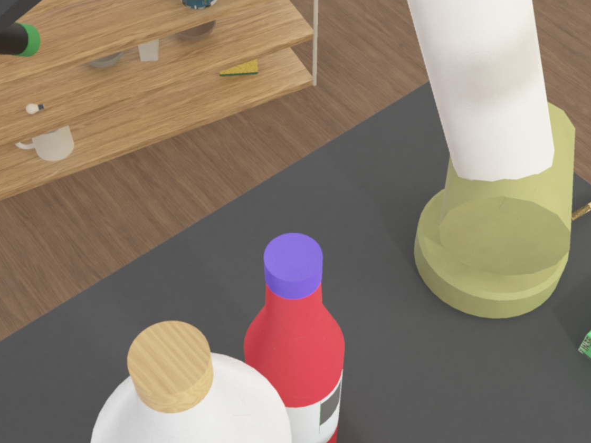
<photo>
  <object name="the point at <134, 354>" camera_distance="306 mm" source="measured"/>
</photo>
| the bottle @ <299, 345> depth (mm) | 466 |
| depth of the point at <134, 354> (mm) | 306 |
